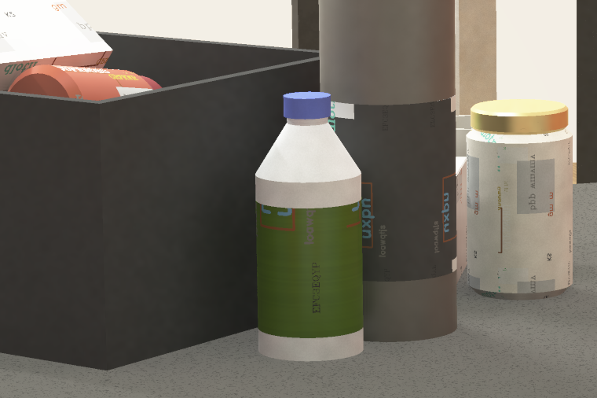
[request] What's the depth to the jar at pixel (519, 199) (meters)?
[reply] Relative to the camera, the jar at pixel (519, 199) sits at a depth of 2.37m.
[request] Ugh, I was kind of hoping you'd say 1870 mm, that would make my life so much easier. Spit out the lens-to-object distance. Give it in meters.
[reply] The jar at pixel (519, 199) has a depth from the camera of 2.37m.
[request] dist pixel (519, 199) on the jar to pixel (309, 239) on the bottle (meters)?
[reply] The straight-line distance between pixel (519, 199) on the jar and pixel (309, 239) on the bottle is 0.22m.
